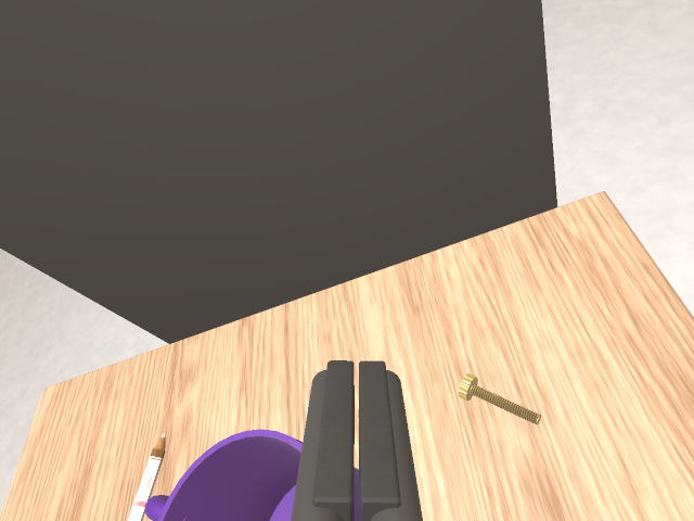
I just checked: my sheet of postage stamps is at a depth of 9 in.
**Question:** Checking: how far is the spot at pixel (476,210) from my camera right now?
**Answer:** 18.3 in

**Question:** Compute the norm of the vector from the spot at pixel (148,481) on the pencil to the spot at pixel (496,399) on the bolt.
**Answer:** 9.4 in

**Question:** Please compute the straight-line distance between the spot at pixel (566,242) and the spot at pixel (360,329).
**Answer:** 5.7 in

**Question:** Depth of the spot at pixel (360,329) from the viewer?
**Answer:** 12 in

